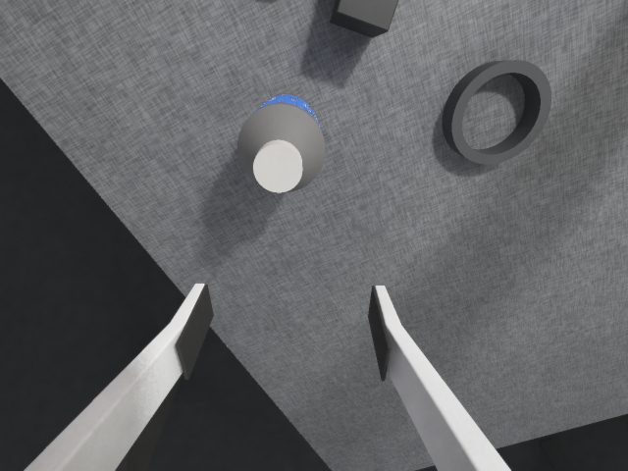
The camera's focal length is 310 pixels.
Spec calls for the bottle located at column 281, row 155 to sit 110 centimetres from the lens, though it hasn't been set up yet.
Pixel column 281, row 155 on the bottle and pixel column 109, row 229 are 124.3 centimetres apart.
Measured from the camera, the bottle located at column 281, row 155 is 18.5 centimetres away.
